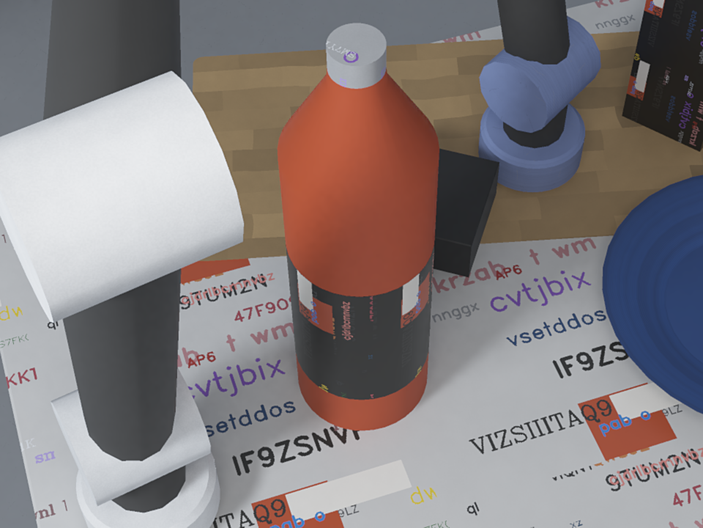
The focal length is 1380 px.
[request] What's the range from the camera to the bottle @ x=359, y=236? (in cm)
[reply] 73.8 cm
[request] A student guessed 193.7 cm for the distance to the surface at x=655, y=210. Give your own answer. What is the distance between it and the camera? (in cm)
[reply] 98.7 cm
